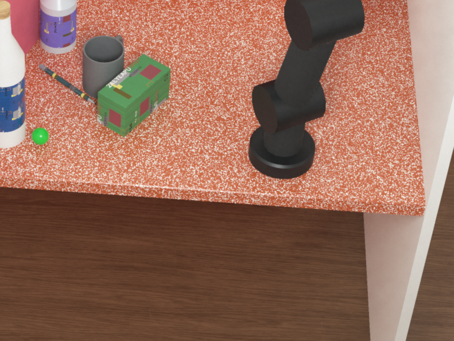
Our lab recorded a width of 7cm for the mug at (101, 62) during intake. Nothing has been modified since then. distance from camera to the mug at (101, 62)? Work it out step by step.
Actual size ≈ 7.0 cm, as given
Opposite edges: (82, 66), (123, 67)
Size in pixels = sqrt((123 - 82)^2 + (67 - 66)^2) = 41 px
Focal length ≈ 1660 px
Distance = focal length * actual size / size in pixels = 1660 * 7.0 / 41 = 283.4 cm
